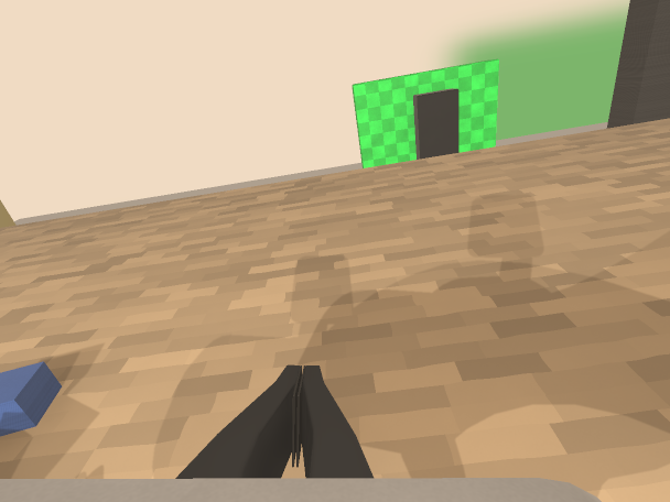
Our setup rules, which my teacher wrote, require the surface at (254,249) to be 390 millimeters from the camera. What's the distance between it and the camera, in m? 0.359 m
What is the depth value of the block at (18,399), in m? 0.186 m
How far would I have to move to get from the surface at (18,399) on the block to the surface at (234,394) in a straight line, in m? 0.115 m
